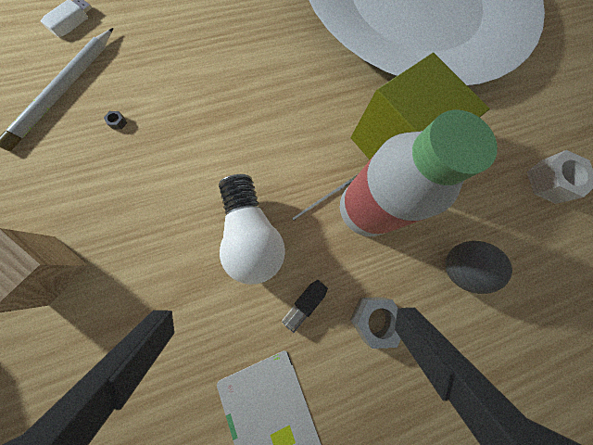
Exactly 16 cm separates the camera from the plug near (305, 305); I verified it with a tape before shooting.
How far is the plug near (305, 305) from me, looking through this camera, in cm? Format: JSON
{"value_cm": 16}
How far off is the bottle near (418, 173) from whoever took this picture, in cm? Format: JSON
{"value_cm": 10.4}
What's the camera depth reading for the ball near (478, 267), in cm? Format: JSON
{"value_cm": 15.2}
